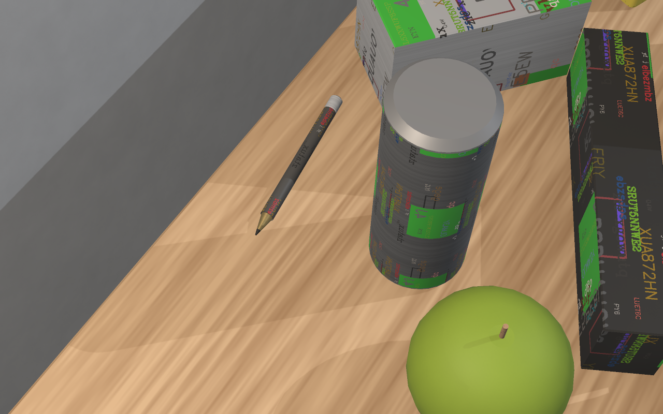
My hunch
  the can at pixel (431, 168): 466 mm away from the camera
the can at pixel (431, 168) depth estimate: 426 mm
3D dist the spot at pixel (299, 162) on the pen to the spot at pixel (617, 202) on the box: 176 mm
